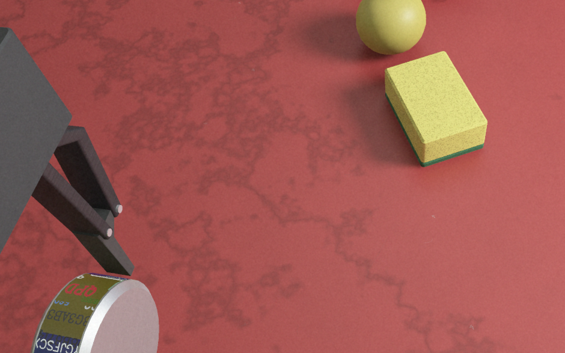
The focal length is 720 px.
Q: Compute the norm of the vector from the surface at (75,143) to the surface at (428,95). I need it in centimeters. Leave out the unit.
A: 35.5
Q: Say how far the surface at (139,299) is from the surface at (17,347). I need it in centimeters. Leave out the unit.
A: 22.1
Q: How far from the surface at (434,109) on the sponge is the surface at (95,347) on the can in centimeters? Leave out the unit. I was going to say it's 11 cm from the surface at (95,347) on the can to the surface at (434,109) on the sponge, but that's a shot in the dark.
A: 36
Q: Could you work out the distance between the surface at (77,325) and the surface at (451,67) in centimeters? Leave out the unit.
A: 40.6
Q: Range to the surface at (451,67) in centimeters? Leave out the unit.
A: 63.9
